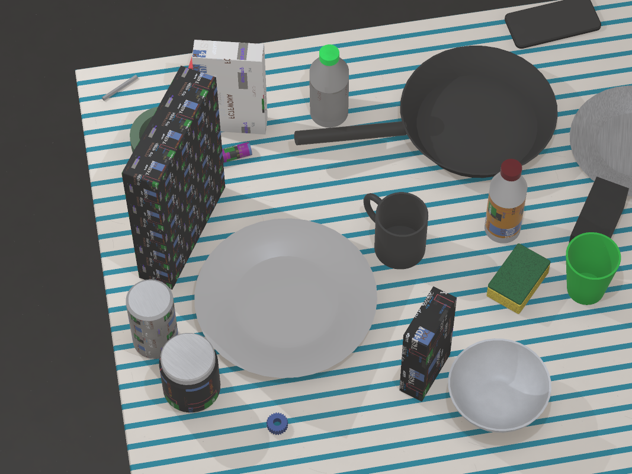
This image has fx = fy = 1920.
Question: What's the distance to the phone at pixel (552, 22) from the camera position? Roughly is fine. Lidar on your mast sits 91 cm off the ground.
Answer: The phone at pixel (552, 22) sits about 305 cm away.

